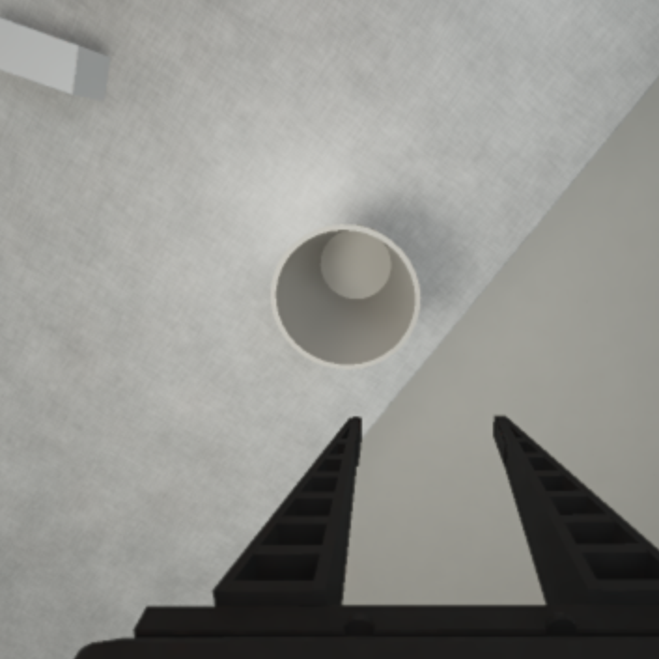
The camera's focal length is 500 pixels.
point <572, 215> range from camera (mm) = 979
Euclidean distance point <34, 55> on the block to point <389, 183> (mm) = 245
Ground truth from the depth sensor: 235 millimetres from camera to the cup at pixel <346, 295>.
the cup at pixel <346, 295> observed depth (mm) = 235
